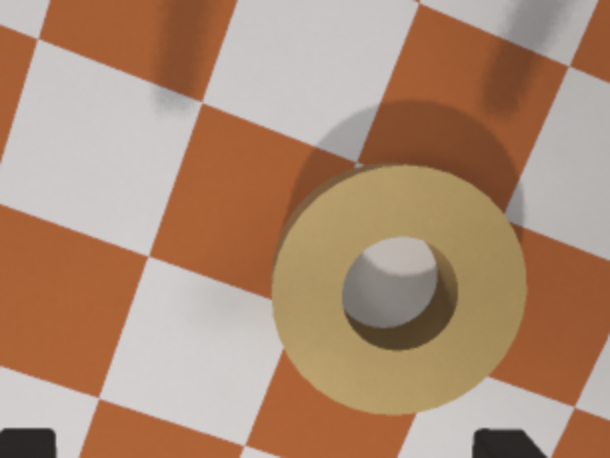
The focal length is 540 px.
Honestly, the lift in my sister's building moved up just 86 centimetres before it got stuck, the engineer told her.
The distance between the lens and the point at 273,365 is 17 centimetres.
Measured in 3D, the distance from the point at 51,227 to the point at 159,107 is 5 centimetres.
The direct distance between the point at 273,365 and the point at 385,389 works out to 4 centimetres.
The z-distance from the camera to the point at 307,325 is 15 centimetres.
